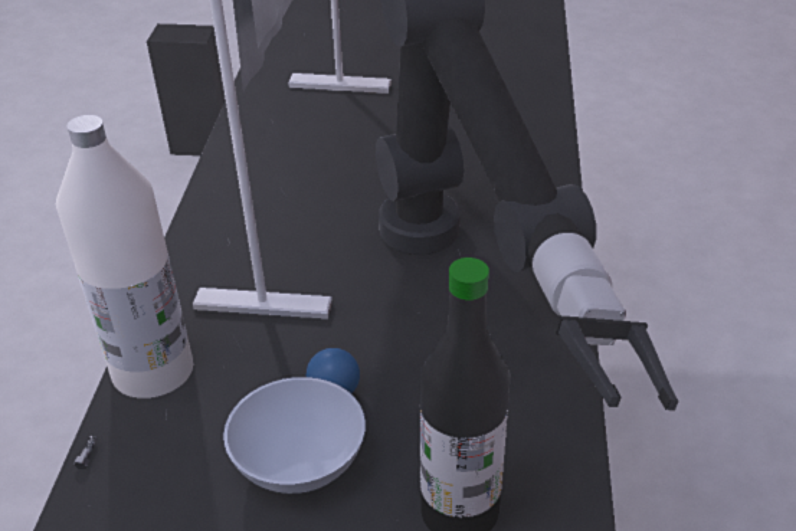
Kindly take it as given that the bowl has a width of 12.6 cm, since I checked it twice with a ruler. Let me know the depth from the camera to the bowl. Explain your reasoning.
True span = 12.6 cm (from the question)
Edge pixels: (250, 478), (340, 387)
Span in the image = √((340 - 250)² + (478 - 387)²) = 128 px
Focal length ≈ 950 px
Depth = focal length · true span / span in the image = 950 · 12.6 / 128 = 93.5 cm
